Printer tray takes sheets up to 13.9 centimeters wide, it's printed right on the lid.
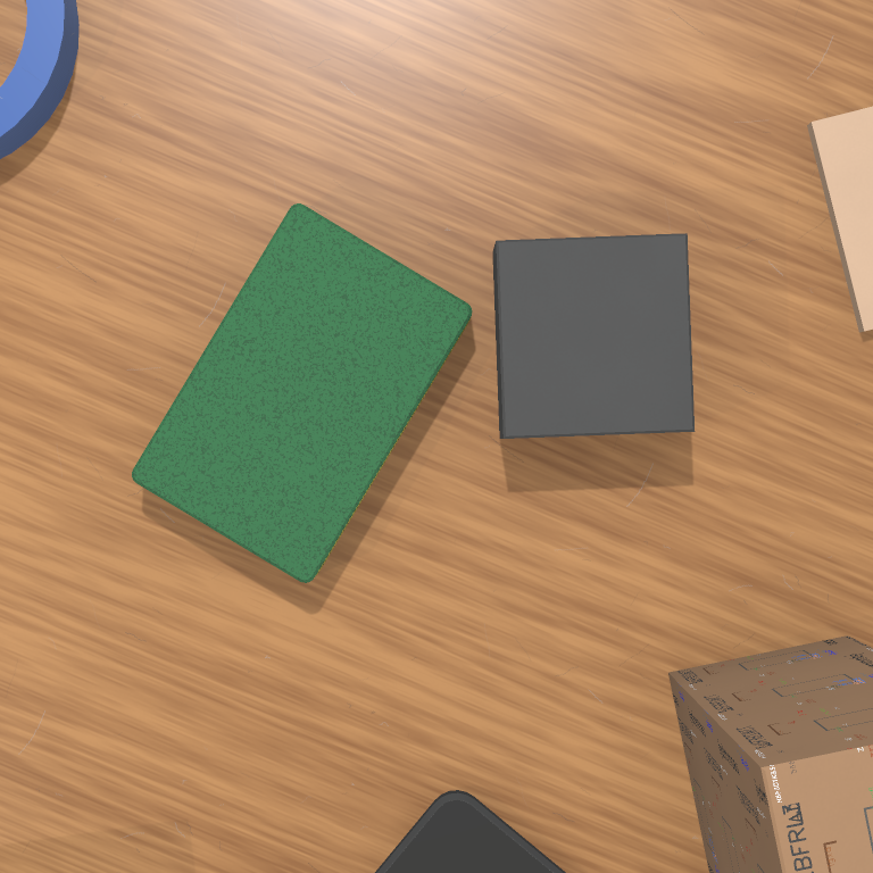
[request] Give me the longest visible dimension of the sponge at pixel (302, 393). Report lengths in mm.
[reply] 108
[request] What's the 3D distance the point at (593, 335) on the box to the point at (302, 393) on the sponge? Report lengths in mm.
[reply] 98
